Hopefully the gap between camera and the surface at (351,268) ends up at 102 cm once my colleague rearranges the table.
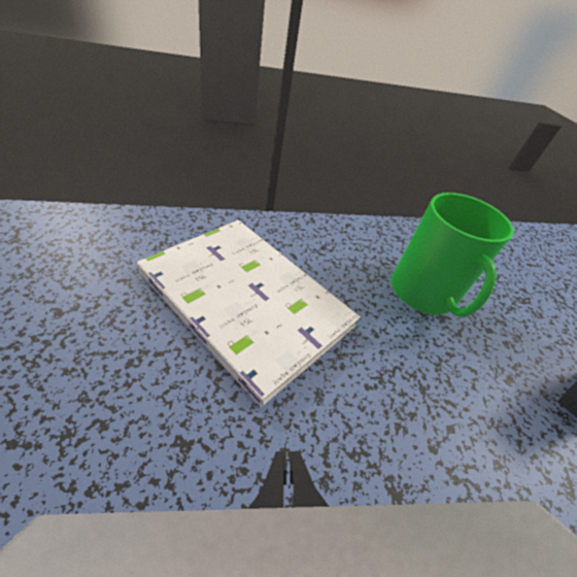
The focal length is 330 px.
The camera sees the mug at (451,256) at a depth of 34.4 cm.
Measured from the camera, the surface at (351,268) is 44.1 cm away.
